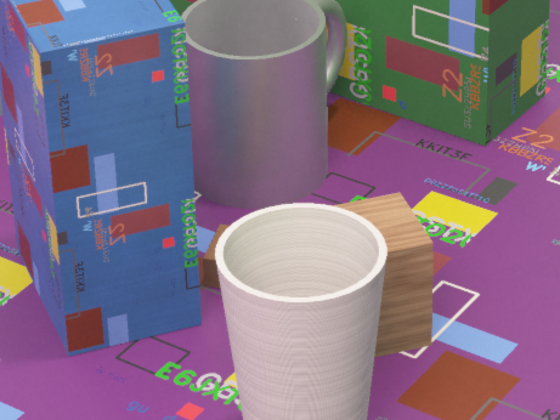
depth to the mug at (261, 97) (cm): 107.9
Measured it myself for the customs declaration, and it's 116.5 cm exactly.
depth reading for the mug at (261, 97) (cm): 116.5
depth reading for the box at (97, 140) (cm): 104.2
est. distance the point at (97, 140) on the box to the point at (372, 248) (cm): 14.1
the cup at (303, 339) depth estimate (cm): 96.1
